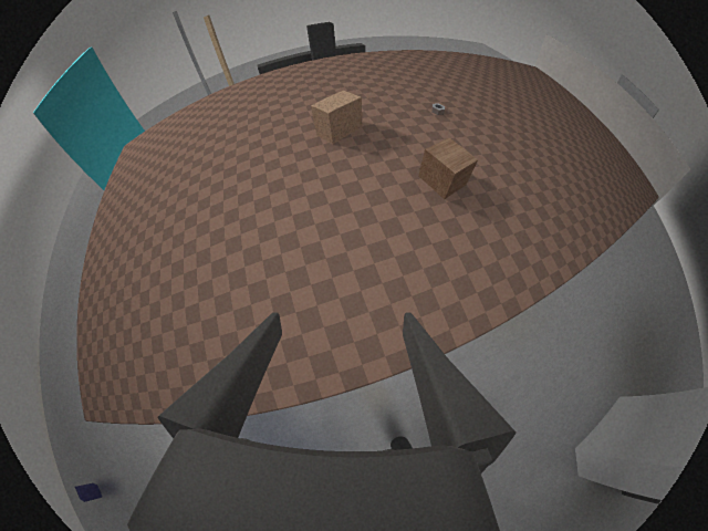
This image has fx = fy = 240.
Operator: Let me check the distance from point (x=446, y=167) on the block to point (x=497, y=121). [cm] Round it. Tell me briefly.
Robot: Straight-line distance, point (x=446, y=167) on the block to point (x=497, y=121): 31 centimeters.
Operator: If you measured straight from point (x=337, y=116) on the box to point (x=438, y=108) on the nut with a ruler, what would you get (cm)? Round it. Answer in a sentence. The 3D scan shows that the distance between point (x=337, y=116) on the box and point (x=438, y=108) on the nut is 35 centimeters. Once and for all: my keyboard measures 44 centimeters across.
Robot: The 3D distance between point (x=337, y=116) on the box and point (x=438, y=108) on the nut comes to 35 centimeters.
